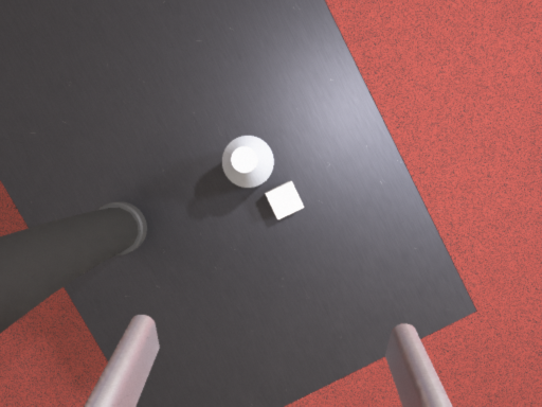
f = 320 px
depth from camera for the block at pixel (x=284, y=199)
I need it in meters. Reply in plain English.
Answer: Maybe 0.506 metres.
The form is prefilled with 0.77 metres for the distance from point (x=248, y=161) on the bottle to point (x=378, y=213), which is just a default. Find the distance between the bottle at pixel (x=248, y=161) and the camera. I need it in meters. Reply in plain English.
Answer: Somewhere near 0.371 metres.
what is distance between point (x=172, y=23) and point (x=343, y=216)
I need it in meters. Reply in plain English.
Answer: Around 0.432 metres.
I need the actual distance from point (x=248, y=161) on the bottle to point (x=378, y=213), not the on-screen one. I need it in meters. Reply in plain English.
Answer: Around 0.287 metres.
